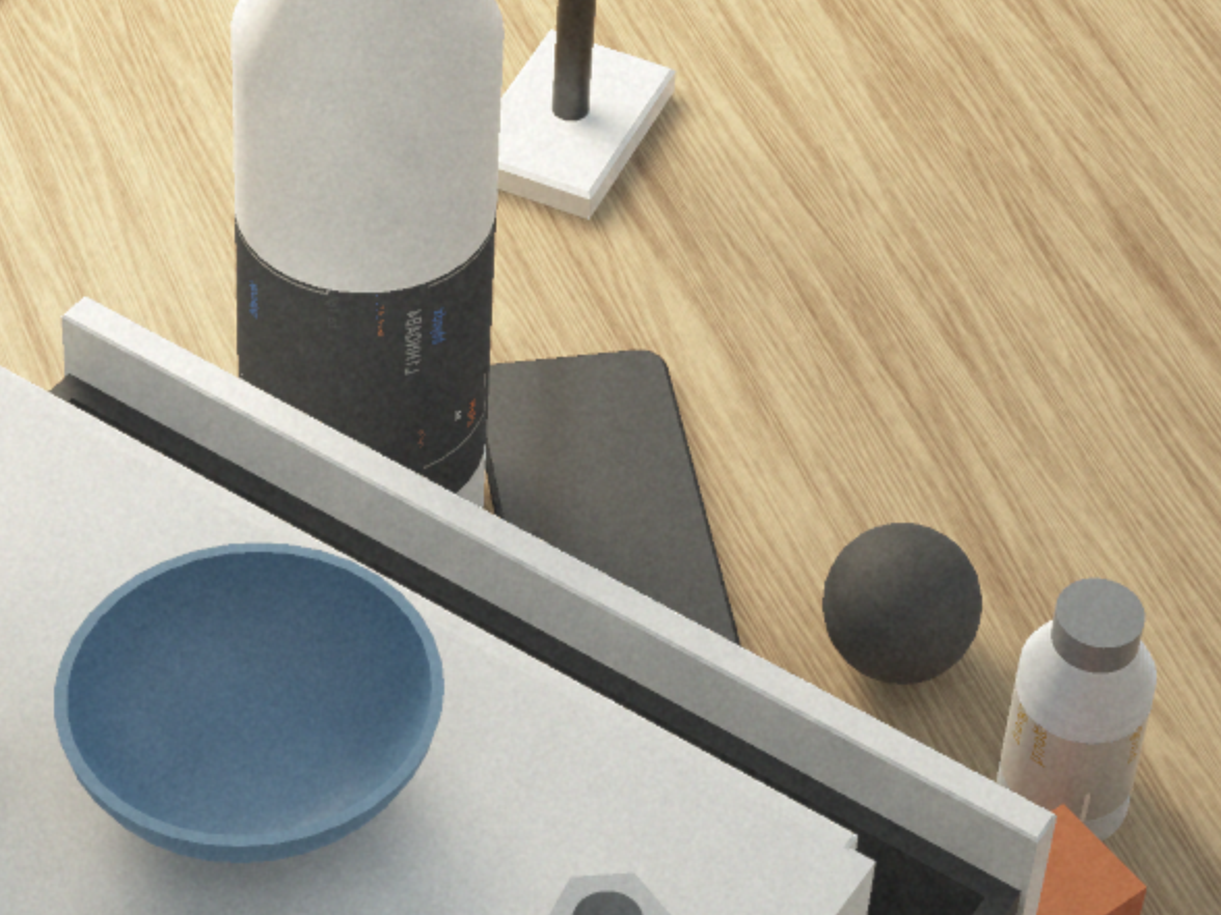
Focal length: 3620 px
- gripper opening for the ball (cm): 5.5
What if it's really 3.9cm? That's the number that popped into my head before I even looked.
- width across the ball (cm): 5.5
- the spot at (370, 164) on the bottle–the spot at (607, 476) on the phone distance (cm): 22.8
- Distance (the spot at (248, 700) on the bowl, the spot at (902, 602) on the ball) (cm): 41.2
